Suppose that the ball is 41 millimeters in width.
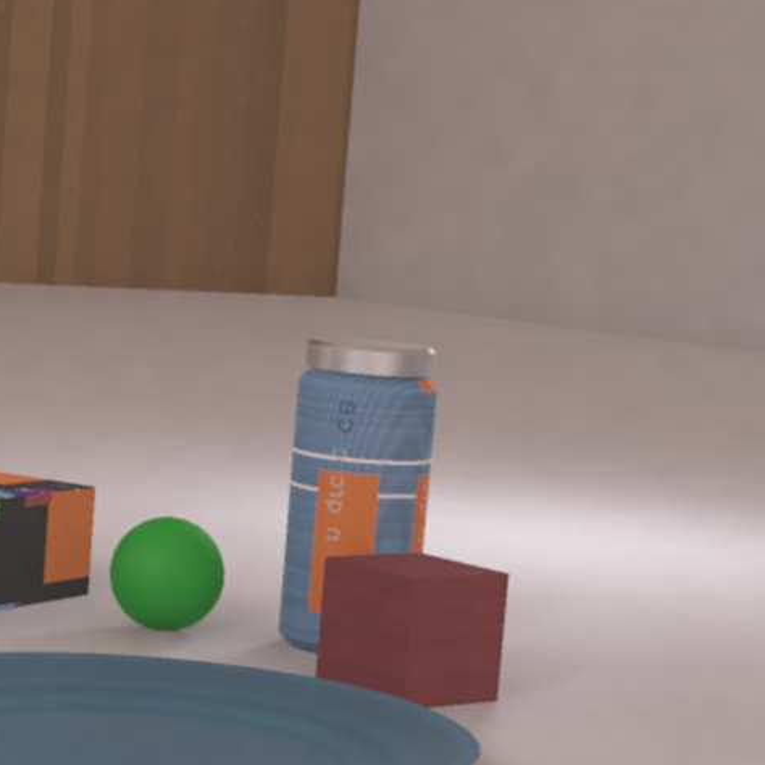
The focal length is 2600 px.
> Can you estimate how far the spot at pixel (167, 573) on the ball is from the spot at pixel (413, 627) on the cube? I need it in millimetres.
127 millimeters
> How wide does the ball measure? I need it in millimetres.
41 millimeters
